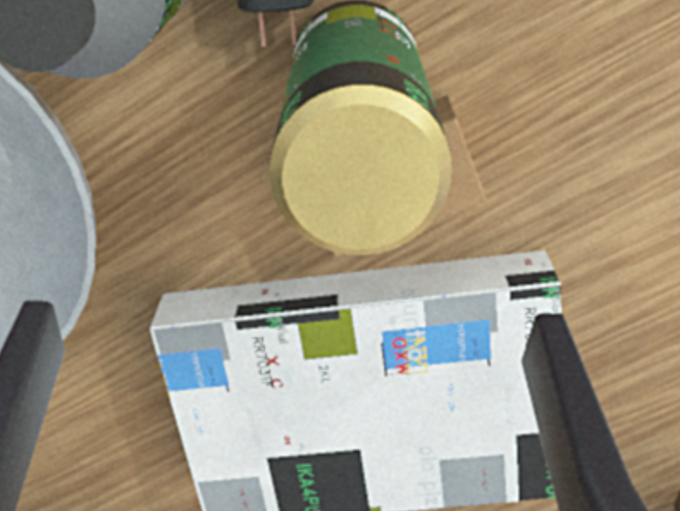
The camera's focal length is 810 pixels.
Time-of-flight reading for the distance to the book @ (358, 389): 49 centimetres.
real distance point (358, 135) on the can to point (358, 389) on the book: 24 centimetres.
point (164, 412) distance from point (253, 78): 24 centimetres.
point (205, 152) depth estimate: 46 centimetres.
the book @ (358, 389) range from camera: 49 centimetres.
